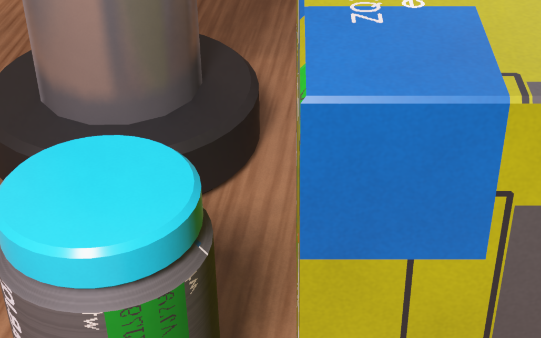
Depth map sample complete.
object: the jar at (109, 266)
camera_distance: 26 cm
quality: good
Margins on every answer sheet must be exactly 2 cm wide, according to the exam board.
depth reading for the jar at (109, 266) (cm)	26
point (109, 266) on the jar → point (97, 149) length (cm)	5.4
